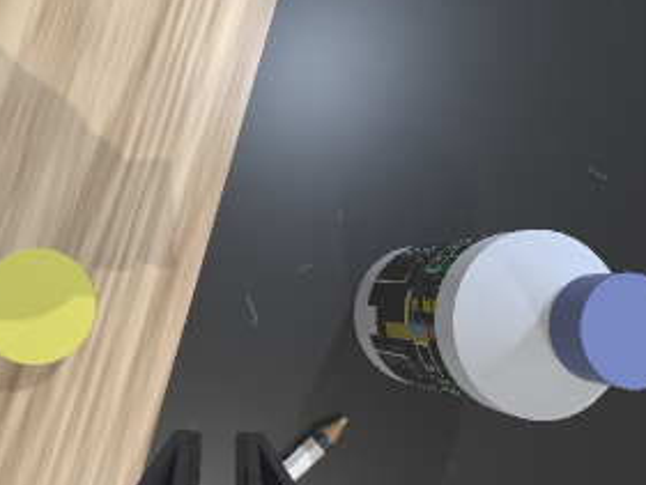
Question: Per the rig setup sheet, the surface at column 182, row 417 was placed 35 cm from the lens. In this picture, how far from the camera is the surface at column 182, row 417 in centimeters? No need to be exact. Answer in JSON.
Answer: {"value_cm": 35}

